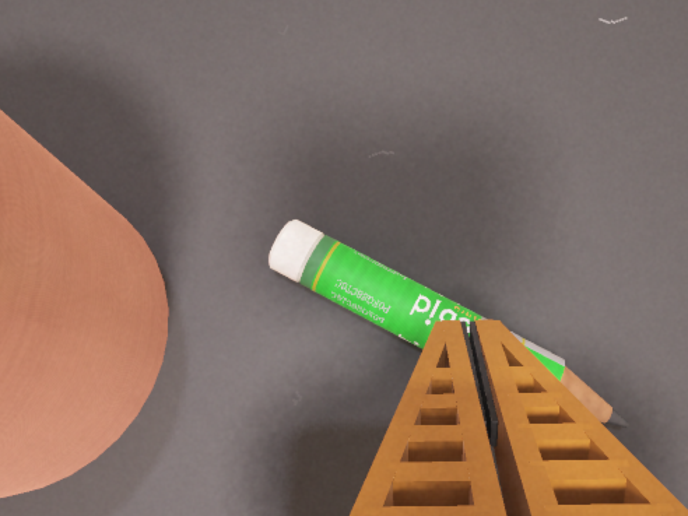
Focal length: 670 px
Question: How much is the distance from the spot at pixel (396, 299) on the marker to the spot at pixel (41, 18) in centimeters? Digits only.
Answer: 13.5

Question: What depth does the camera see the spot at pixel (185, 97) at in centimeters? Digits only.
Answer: 19.3

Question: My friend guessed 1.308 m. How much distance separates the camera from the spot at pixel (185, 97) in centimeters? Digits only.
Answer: 19.3

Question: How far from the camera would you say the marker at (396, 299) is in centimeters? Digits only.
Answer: 16.4

